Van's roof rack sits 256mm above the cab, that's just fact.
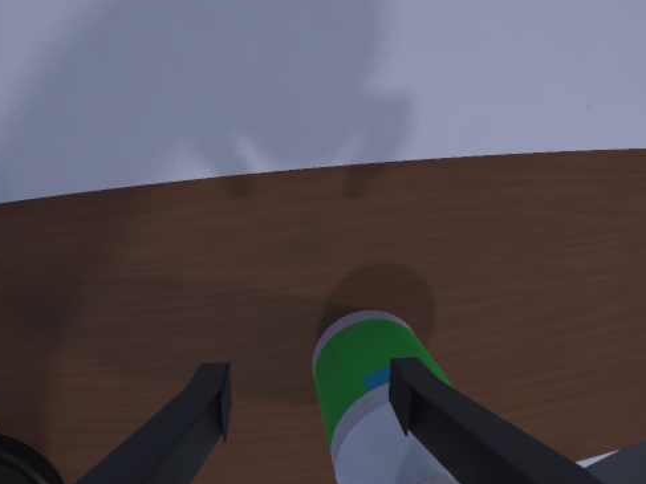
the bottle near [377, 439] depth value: 199mm
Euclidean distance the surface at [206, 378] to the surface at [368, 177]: 175mm
